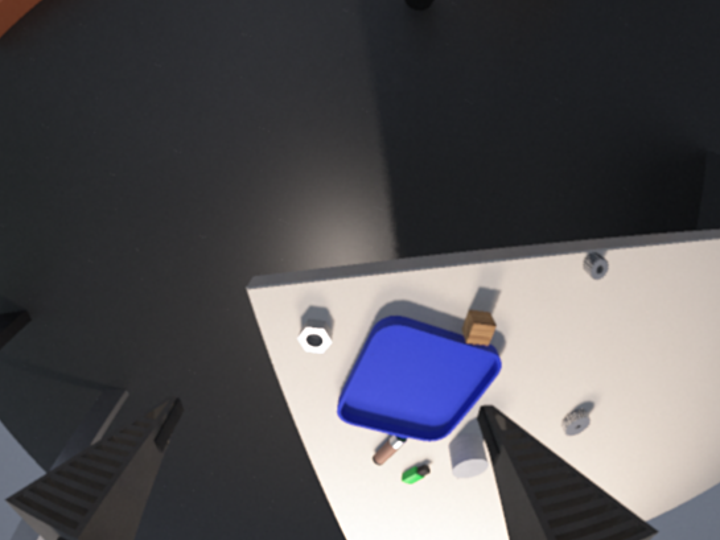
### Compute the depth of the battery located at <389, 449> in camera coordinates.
The camera is 18.1 inches from the battery located at <389, 449>.

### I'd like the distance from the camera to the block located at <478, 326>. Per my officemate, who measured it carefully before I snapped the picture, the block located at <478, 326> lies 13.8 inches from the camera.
Using the given value, 13.8 inches.

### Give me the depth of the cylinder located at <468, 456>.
17.1 inches.

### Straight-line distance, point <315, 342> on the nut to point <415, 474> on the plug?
11.9 inches

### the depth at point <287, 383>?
The camera is 16.9 inches from point <287, 383>.

